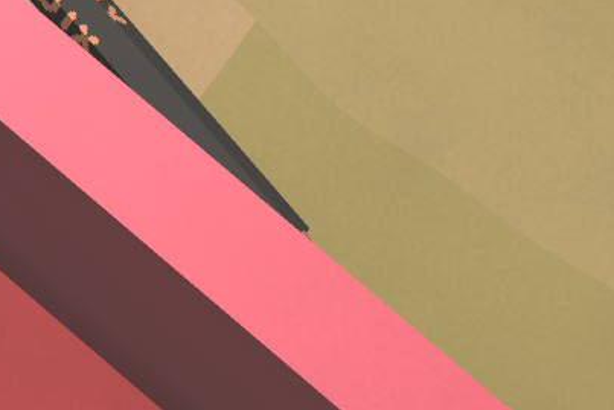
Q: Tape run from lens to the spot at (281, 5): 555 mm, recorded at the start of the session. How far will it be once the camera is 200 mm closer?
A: Going by the figure you gave, it's 355 mm.
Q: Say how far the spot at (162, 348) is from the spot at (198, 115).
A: Straight line: 64 mm.
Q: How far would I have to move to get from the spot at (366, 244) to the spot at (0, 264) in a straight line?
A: I get 49 mm.
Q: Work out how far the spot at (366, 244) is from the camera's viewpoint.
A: That's 549 mm.
